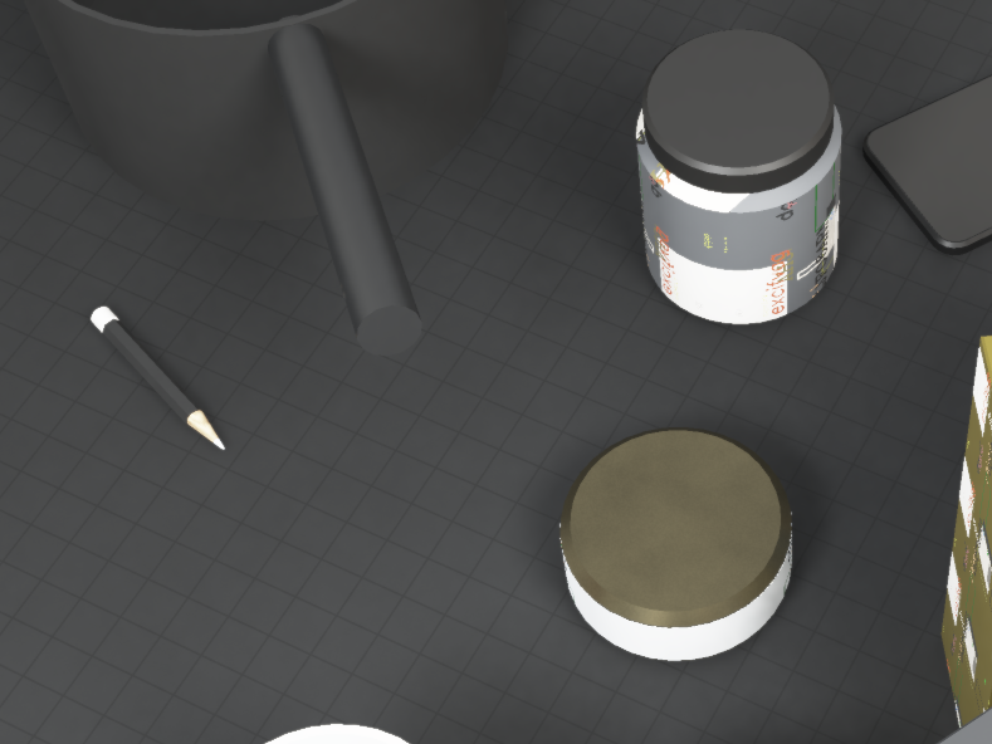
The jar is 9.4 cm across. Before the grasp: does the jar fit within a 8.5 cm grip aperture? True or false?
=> False
